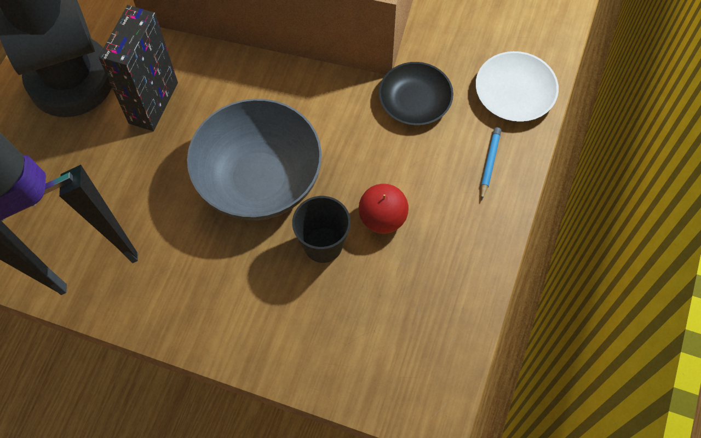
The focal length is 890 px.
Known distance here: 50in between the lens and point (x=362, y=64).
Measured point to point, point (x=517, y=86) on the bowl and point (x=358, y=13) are 10in apart.
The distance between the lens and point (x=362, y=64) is 50in.
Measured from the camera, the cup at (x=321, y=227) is 46in away.
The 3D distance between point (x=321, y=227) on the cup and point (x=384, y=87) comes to 9in.
